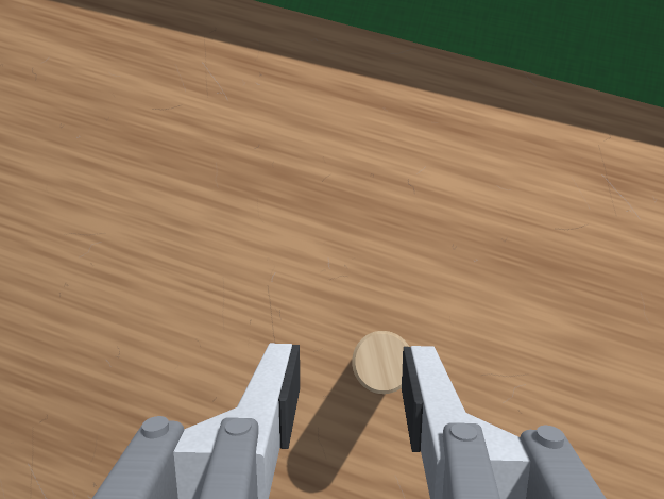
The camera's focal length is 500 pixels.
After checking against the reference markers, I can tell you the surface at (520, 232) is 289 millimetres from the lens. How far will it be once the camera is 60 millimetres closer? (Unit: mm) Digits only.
229
